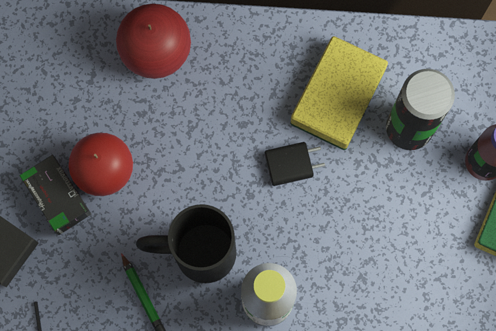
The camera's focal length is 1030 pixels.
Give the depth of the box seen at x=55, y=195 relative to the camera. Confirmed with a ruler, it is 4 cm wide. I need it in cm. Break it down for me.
Real size ≈ 4.0 cm (given)
Edge pixels: (38, 205), (72, 184)
Size in pixels = √((72 − 38)² + (205 − 184)²) = 40 px
Depth = focal length × real size ÷ size in pixels = 1030 × 4.0 ÷ 40 = 103.0 cm
